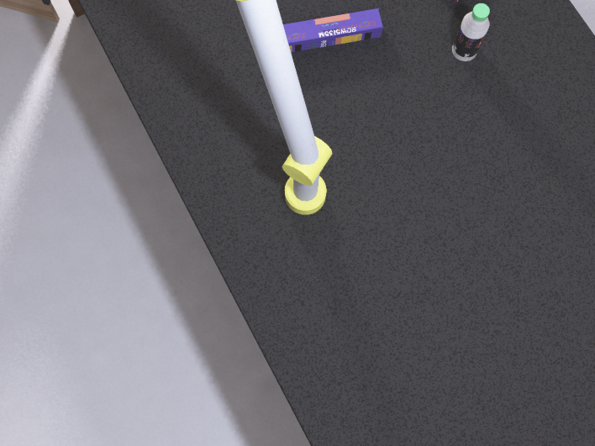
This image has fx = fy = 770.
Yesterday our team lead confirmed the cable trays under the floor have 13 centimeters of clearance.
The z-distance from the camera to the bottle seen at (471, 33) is 148 centimeters.
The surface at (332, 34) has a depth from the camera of 155 centimeters.
